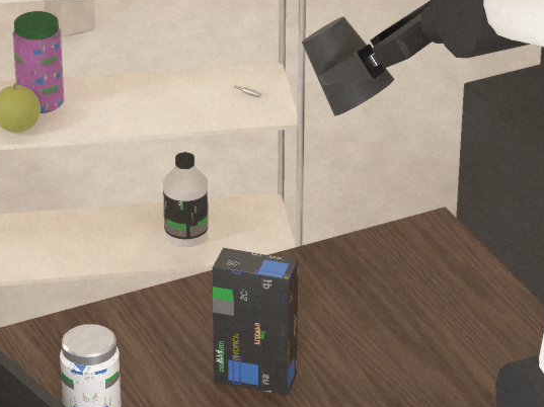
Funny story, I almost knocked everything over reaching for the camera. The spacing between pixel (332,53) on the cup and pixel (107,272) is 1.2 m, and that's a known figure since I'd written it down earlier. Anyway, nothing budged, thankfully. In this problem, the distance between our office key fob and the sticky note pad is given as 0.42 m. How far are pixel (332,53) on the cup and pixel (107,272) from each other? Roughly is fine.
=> 1.2 m.
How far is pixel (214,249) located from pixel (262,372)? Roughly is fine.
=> 1.2 m.
